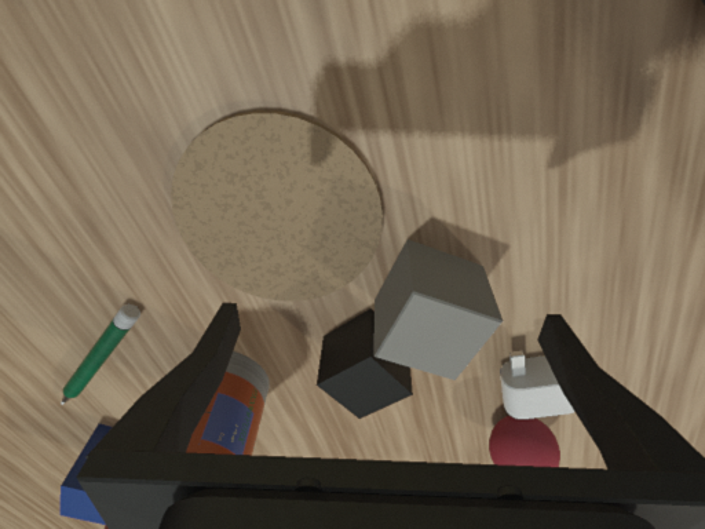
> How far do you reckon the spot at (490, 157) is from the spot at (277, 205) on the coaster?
Approx. 9.1 centimetres.
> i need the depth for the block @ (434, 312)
Approx. 16.7 centimetres.
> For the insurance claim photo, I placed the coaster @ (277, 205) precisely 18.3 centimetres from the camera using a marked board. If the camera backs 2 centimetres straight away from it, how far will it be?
20.3 centimetres.
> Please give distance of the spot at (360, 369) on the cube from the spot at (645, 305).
Approx. 14.6 centimetres.
